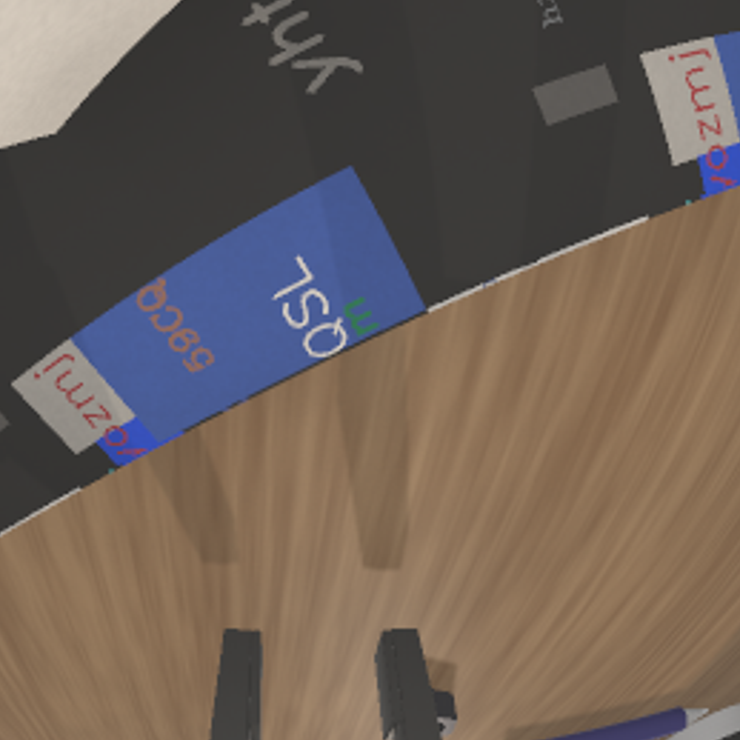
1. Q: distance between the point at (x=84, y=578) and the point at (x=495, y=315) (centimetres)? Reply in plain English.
A string stretched from the point at (x=84, y=578) to the point at (x=495, y=315) would measure 10.7 cm.
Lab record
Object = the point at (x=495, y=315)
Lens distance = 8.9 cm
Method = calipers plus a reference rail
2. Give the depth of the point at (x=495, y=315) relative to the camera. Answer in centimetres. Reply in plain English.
Measured from the camera, the point at (x=495, y=315) is 8.9 cm away.
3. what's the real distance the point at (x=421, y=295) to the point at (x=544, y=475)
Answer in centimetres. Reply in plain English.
The 3D distance between the point at (x=421, y=295) and the point at (x=544, y=475) comes to 6.2 cm.
